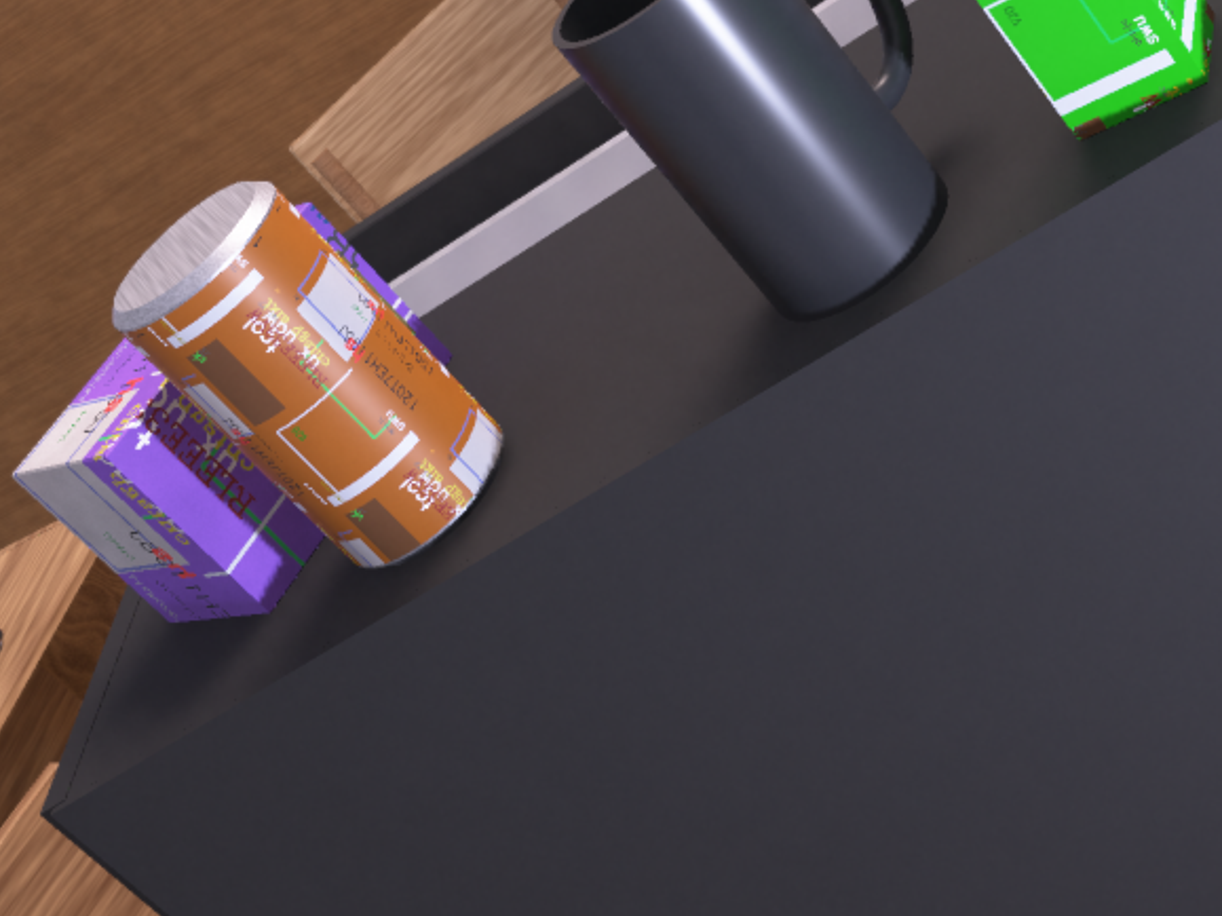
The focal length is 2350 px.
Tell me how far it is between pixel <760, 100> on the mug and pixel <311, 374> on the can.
0.171 metres
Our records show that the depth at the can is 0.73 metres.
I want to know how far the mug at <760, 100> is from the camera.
0.677 metres
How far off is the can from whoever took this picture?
0.73 metres
